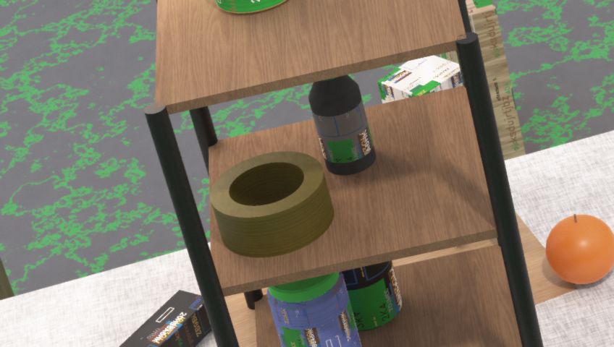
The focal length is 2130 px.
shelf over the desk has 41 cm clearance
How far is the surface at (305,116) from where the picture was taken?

451 cm

